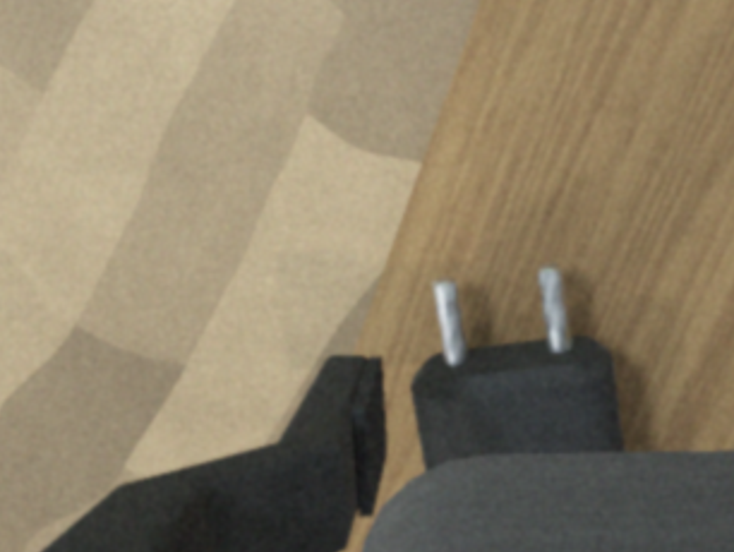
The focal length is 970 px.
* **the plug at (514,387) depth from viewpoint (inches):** 6.7
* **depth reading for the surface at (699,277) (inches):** 6.9
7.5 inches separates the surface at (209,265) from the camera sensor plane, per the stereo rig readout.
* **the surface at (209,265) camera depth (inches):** 7.5
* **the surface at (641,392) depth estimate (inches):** 7.2
